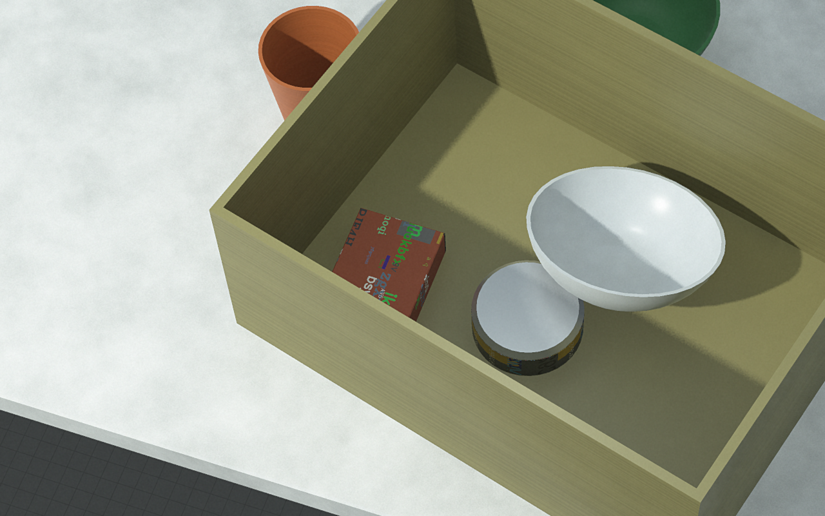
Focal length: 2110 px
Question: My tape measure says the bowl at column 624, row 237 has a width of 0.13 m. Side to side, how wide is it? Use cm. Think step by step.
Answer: Real size ≈ 13.0 cm (your figure)
No estimate is needed, so the answer is 13.0 cm.
